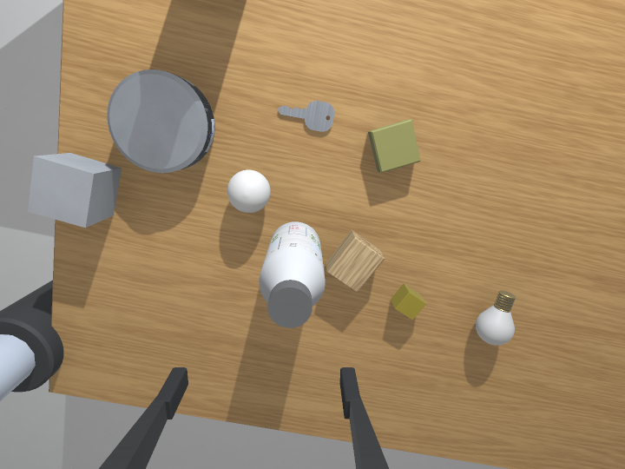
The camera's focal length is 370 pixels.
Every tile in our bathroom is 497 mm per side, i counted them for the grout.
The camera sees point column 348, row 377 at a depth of 157 mm.
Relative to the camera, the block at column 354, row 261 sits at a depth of 357 mm.
